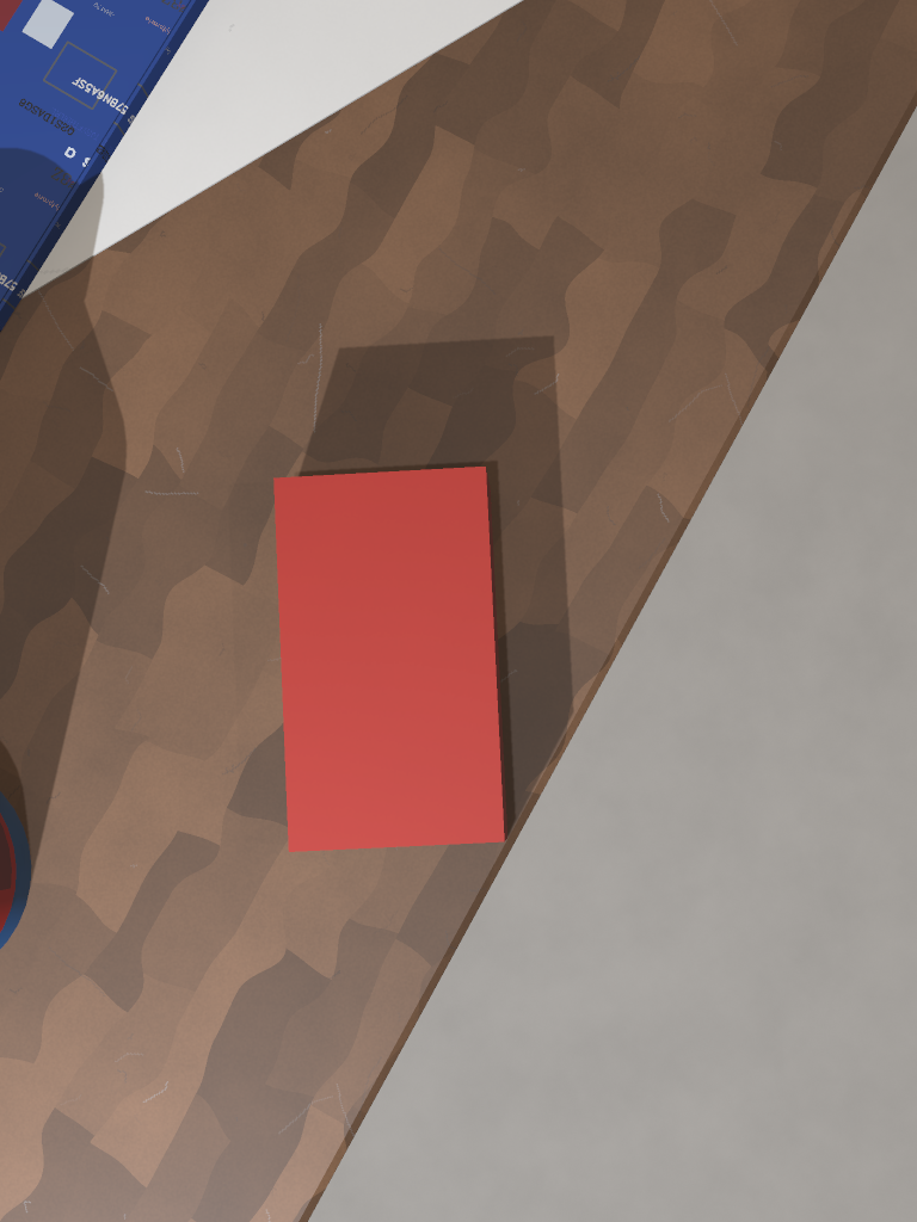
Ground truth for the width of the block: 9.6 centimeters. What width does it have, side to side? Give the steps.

True size = 9.6 cm (from the question)
There's nothing to calculate: the width is 9.6 cm.
